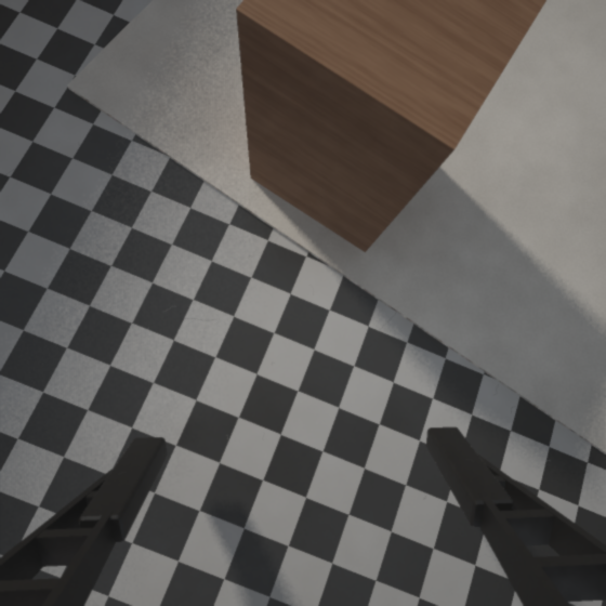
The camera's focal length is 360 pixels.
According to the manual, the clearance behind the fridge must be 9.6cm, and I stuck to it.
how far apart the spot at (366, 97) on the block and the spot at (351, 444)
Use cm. 11.1
